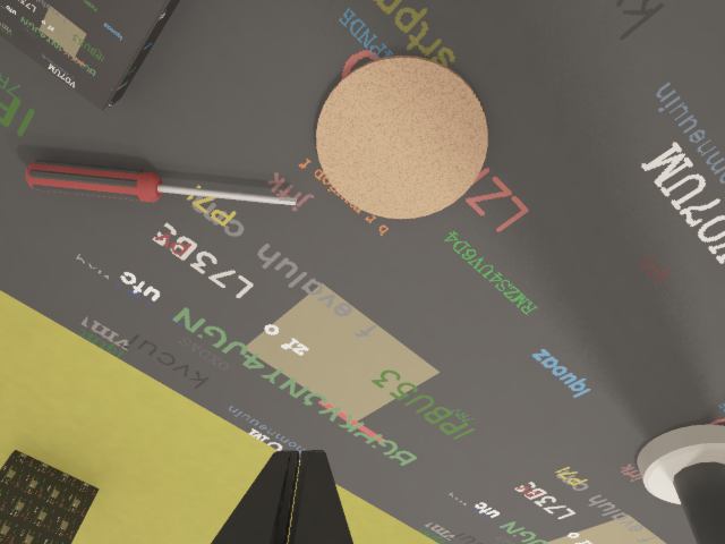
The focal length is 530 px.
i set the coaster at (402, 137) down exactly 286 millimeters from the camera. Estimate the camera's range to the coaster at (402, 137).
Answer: 286 millimeters
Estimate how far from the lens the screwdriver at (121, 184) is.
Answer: 304 millimeters
